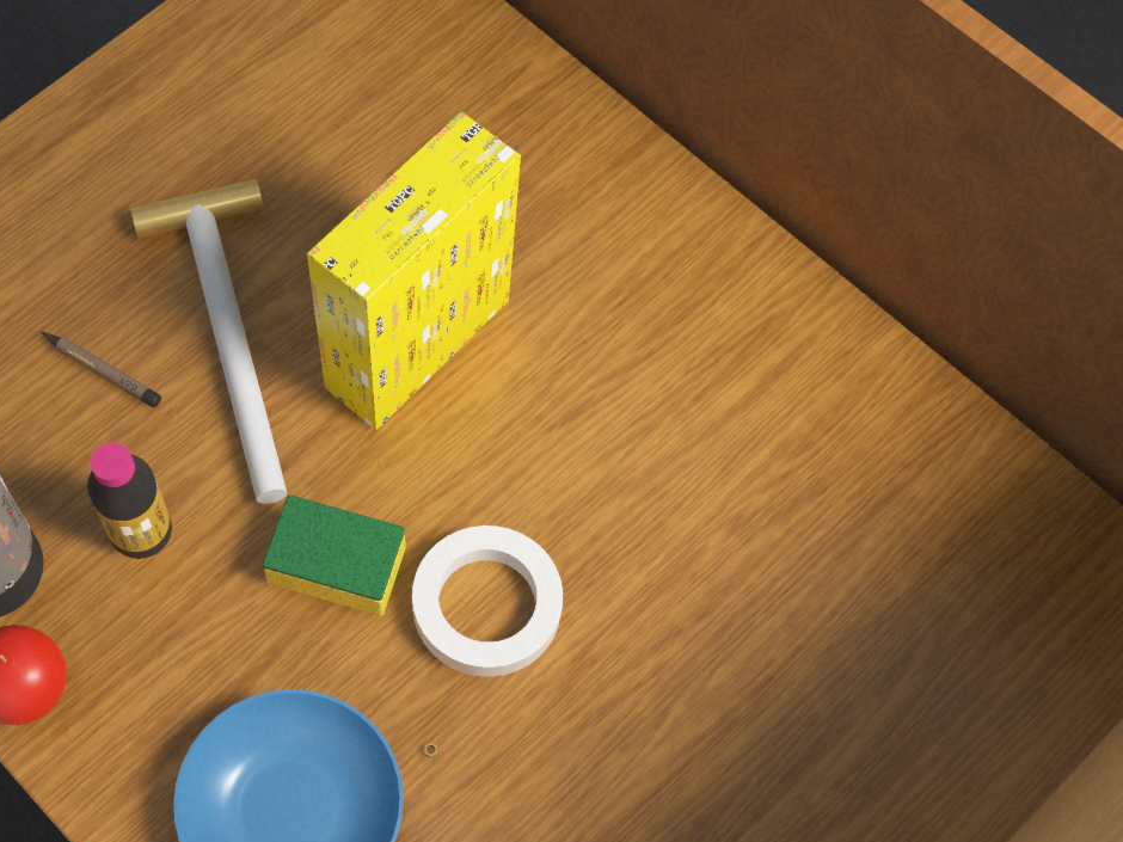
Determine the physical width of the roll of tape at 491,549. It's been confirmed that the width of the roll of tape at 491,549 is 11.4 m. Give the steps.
11.4 m can't be right, so I'll go by the picture.
Distance from the camera ≈ 125.0 cm
Edges: (412, 601), (562, 601)
Apparent size = 562 - 412 = 150 px
Focal length ≈ 1630 px
True size = distance from the camera * apparent size / focal length = 125.0 * 150 / 1630 = 11.5 cm
